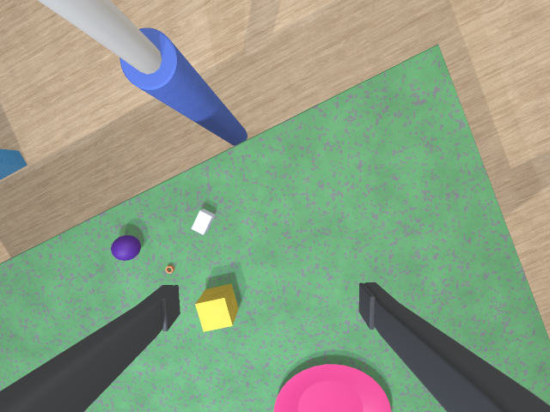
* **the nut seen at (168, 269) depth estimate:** 41.5 cm
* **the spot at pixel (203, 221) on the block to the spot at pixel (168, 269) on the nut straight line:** 11.8 cm
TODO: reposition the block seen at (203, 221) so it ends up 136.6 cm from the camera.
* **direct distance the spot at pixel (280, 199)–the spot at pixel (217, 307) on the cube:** 20.2 cm
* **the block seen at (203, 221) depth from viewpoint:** 38.3 cm
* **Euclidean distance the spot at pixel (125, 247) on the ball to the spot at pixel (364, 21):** 117.7 cm
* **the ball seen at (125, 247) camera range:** 37.5 cm
